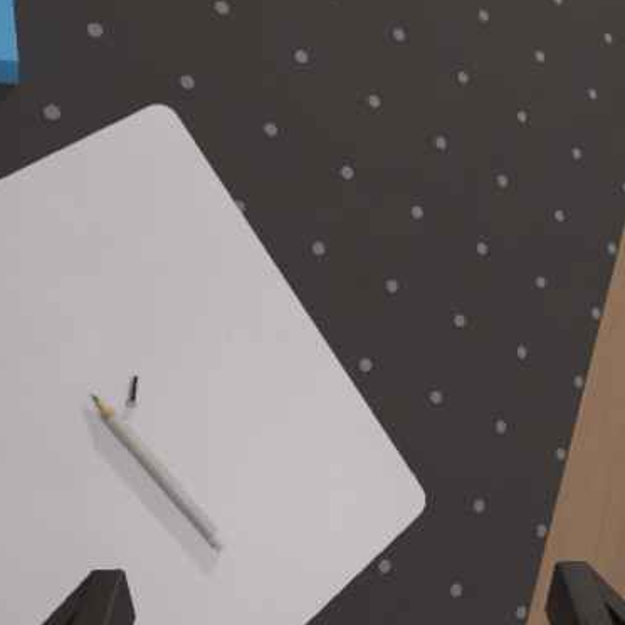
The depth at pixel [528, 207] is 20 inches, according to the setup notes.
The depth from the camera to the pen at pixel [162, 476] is 14.7 inches.
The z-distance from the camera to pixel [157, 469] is 14.7 inches.
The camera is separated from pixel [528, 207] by 20 inches.
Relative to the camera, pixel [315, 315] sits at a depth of 16.9 inches.
